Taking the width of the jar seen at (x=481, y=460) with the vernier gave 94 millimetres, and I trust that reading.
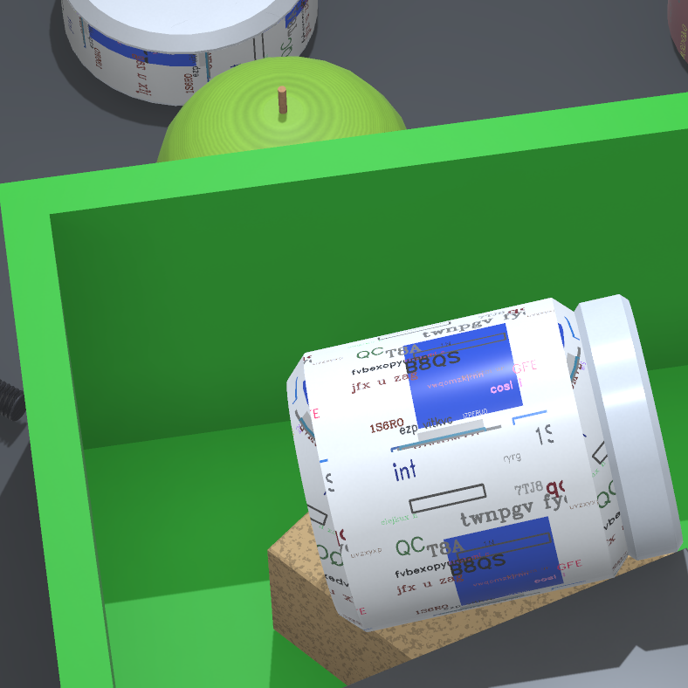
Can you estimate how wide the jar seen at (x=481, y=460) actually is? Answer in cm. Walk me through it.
Real size = 9.4 cm (your figure)
No estimate is needed, so the answer is 9.4 cm.
